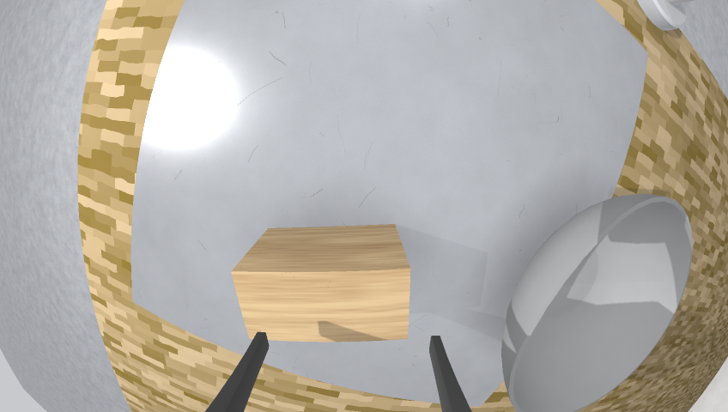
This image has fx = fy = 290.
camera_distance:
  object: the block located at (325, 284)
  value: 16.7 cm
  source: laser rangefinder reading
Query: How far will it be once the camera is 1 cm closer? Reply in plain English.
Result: That would be 15.7 cm.
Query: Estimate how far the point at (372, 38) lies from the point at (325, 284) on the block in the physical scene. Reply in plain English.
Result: Straight line: 18.4 cm.
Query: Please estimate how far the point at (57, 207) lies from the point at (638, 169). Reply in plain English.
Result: It comes to 238.4 cm.
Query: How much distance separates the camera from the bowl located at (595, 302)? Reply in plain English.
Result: That's 26.3 cm.
